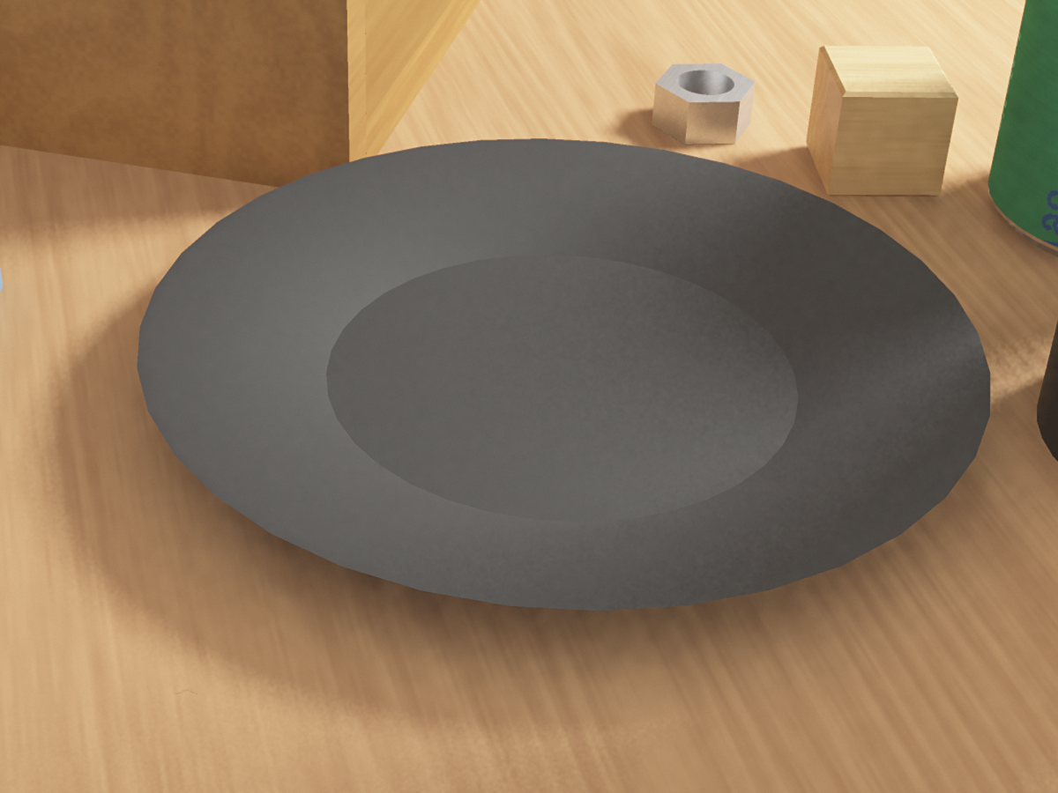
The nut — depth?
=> 51.9 cm.
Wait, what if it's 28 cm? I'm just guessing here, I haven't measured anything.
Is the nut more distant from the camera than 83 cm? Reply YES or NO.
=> NO.
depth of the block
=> 49.1 cm.
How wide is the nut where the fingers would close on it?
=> 2.8 cm.
